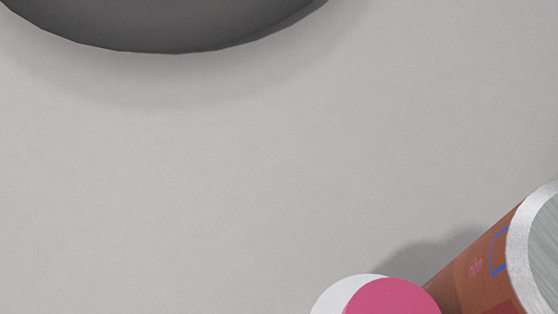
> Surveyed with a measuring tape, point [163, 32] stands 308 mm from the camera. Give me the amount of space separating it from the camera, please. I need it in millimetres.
308
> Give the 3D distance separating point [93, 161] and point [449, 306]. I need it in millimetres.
171
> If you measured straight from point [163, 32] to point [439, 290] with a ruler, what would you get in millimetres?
177
